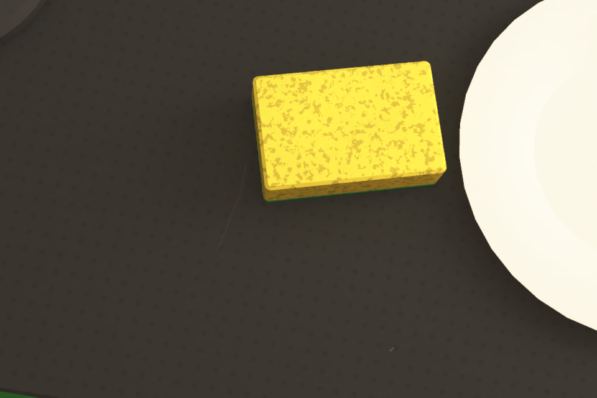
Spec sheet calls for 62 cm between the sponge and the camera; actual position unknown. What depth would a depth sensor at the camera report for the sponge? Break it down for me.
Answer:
Real size ≈ 11.2 cm
Edge pixels: (256, 140), (438, 121)
Size in pixels = √((438 − 256)² + (140 − 121)²) = 183 px
Focal length ≈ 1020 px
Depth = focal length × real size ÷ size in pixels = 1020 × 11.2 ÷ 183 = 62.4 cm
